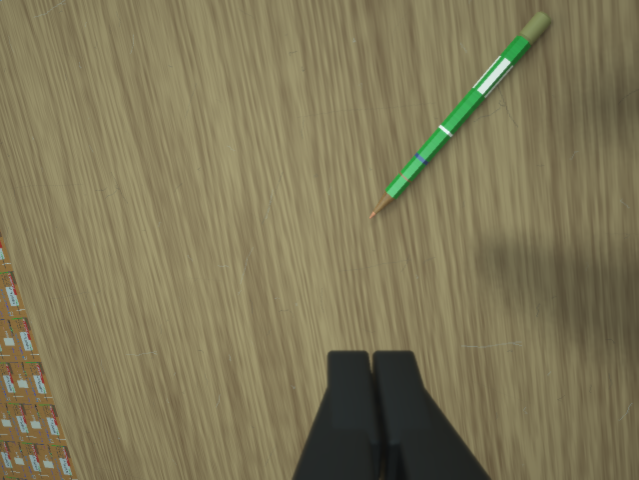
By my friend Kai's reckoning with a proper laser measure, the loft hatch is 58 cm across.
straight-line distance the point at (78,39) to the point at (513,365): 34.9 cm.
